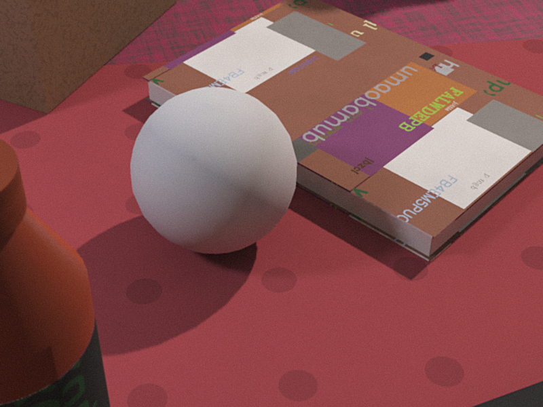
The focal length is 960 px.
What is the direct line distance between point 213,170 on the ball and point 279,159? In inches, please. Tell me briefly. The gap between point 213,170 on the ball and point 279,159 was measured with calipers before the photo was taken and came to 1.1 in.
No need to estimate: it's 1.1 in.
